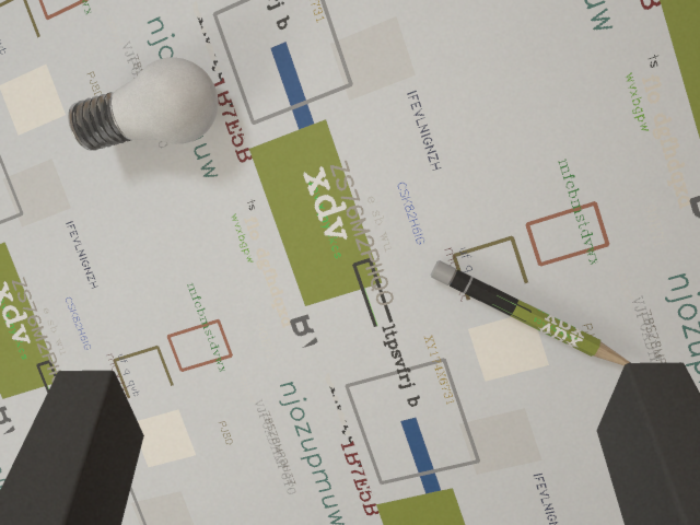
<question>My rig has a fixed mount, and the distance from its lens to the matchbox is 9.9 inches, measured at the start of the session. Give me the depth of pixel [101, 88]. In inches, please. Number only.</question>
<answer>14.1</answer>
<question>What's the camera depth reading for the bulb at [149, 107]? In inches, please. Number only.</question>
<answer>12.3</answer>
